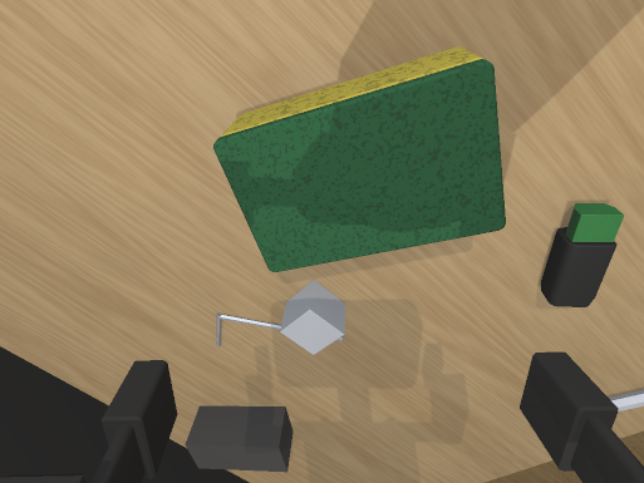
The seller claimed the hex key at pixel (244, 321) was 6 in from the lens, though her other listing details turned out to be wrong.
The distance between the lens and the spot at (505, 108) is 7 in.
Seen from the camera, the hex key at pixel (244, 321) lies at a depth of 10 in.
